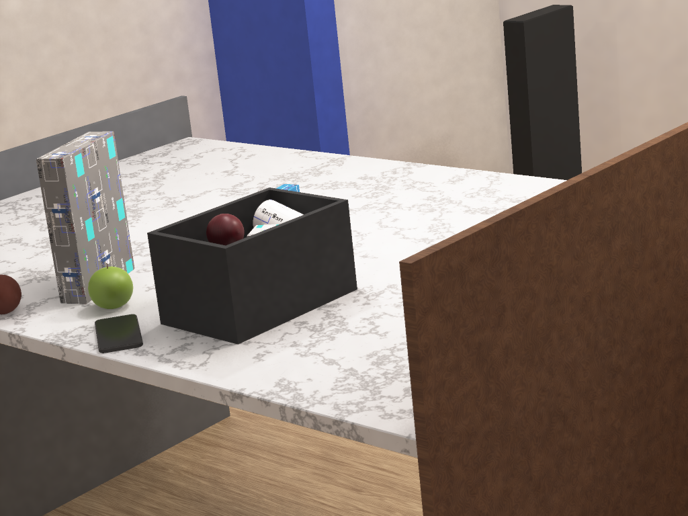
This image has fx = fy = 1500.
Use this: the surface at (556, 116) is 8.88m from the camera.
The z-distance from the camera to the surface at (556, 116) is 8.88m.
